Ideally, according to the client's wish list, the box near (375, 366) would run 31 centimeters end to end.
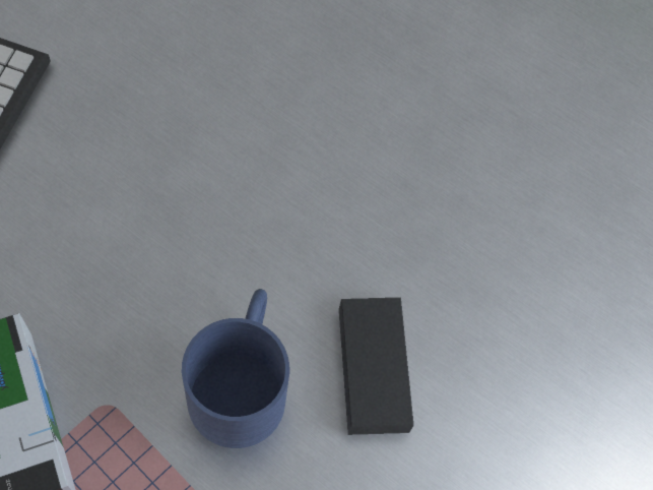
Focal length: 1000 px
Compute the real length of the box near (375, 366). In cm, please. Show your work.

Distance ≈ 74.9 cm
Edge pixels: (371, 298), (381, 434)
Size in the image = √((381 − 371)² + (434 − 298)²) = 136 px
Physical size = distance × size in the image / focal length = 74.9 × 136 / 1000 = 10.2 cm
